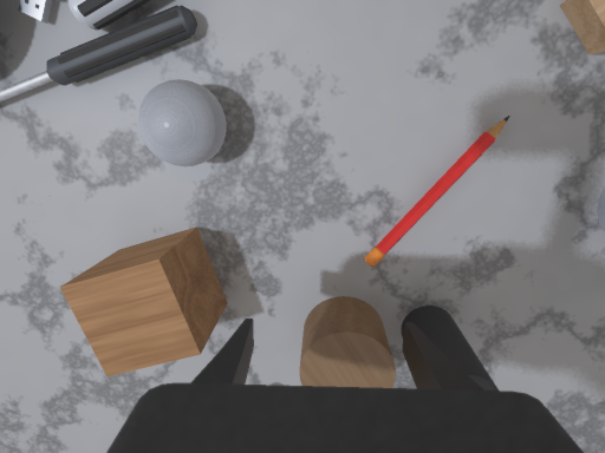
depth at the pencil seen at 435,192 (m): 0.19
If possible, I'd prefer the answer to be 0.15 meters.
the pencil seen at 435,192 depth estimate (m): 0.19
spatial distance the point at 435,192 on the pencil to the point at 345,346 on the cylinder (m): 0.091
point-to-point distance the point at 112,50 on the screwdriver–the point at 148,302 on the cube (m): 0.12
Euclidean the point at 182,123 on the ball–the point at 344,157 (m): 0.083
